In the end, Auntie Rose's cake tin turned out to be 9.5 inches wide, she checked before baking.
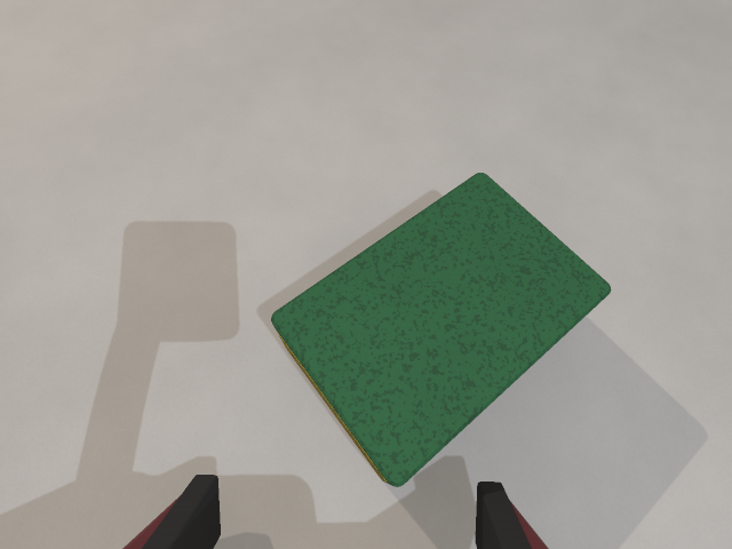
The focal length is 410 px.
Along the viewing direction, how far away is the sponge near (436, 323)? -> approx. 4.8 inches
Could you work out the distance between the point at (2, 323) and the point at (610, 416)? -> approx. 8.7 inches
